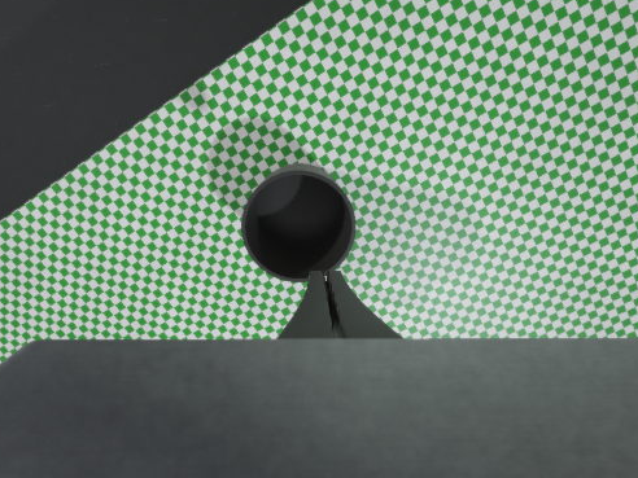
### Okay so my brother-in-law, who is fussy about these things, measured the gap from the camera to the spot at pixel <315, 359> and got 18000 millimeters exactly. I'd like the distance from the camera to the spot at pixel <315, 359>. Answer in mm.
It looks closer to 64 millimeters, so I'd double-check that 18000 millimeters.

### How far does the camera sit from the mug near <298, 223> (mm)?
~346 millimeters

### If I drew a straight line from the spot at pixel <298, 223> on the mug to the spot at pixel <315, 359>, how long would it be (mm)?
~285 millimeters

